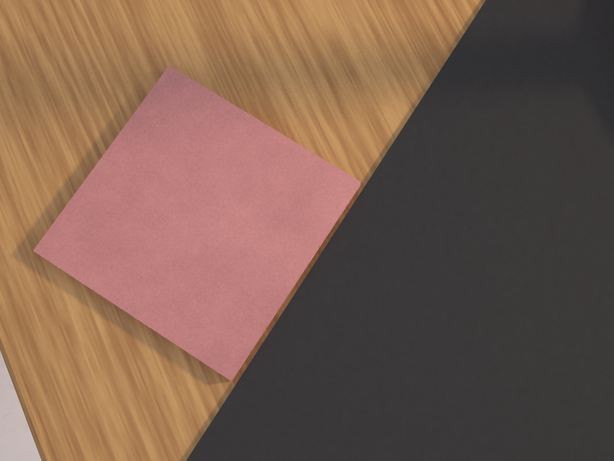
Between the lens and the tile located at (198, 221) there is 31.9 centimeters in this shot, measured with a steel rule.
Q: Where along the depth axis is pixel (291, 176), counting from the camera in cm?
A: Approximately 32.3 centimeters.
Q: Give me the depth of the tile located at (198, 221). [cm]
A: 31.9 centimeters.
